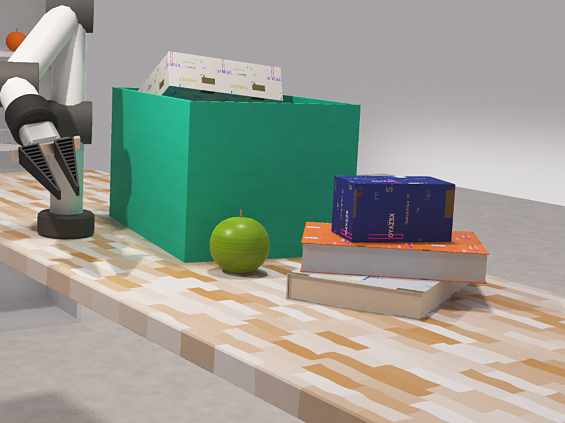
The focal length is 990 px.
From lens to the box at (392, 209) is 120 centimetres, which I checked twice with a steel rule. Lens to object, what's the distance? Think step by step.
Distance from the camera = 120.0 cm (as stated)
Answer: 120.0 cm
